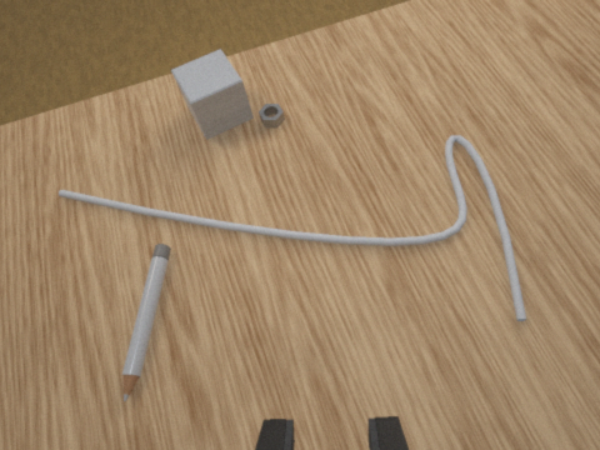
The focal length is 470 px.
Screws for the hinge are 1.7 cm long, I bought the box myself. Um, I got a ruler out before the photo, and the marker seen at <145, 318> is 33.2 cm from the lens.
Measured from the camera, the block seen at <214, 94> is 38.6 cm away.
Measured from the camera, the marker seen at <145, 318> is 33.2 cm away.
